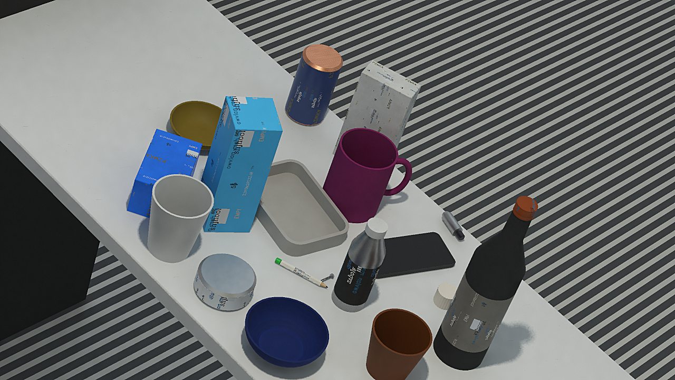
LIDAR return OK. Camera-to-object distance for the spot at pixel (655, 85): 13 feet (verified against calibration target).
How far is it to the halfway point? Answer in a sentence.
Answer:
That comes to 6.5 feet.
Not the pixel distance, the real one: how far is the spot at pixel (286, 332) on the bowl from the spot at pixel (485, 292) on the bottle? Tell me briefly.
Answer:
Straight line: 0.8 feet.
